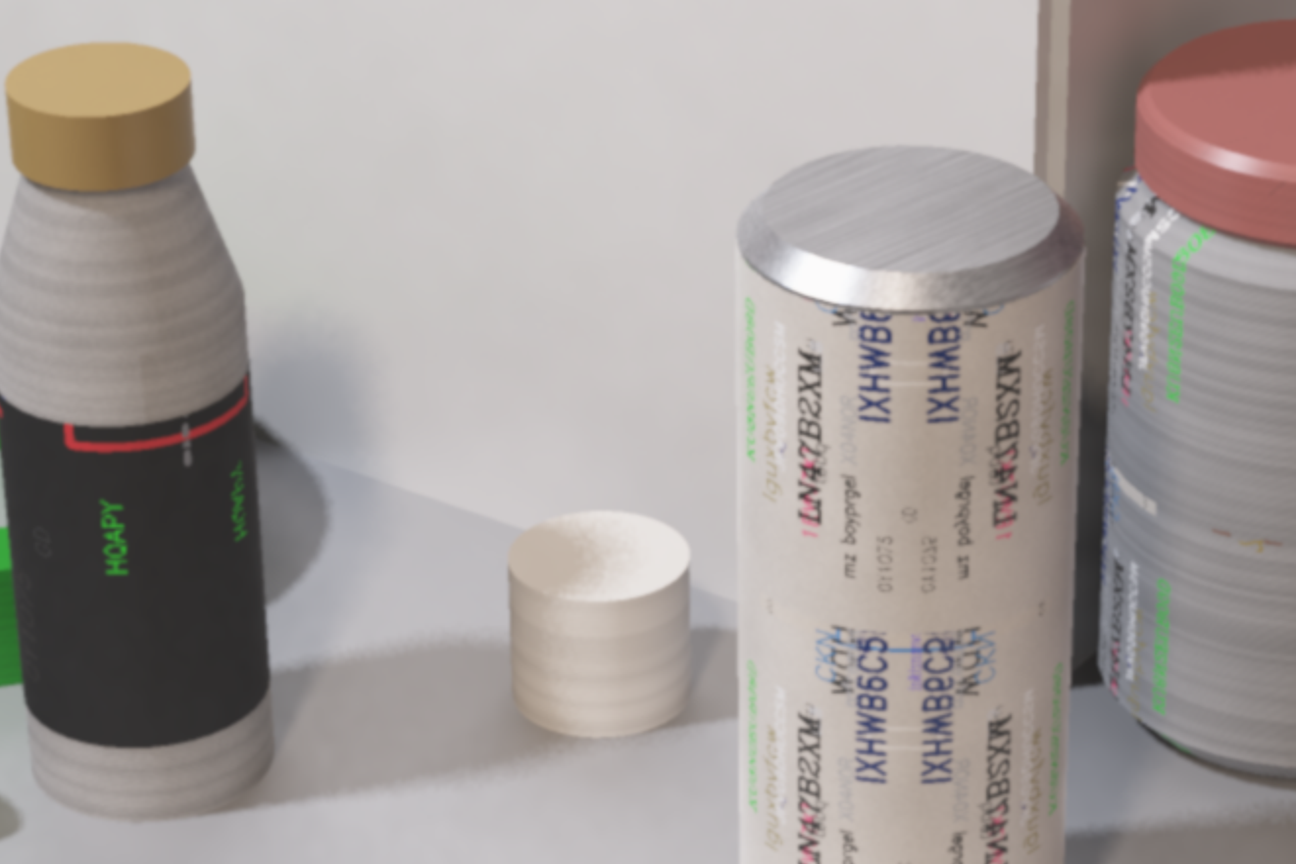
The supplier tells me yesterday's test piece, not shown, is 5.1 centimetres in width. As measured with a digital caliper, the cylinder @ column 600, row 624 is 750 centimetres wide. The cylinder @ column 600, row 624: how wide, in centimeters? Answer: That 750 centimetres doesn't fit this picture. I'd estimate 3.1 centimetres.
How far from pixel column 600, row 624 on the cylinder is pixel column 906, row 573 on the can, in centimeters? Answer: 12.1 centimetres
